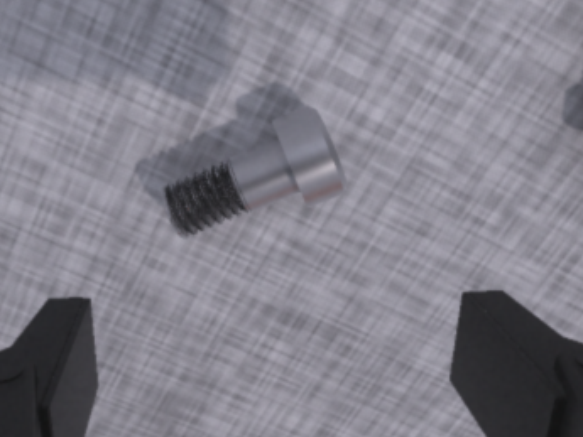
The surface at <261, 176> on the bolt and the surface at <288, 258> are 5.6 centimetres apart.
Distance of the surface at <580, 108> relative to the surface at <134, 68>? 17.1 centimetres
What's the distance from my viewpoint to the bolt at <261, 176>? 20.2 centimetres
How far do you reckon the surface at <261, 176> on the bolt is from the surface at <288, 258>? 5.6 centimetres
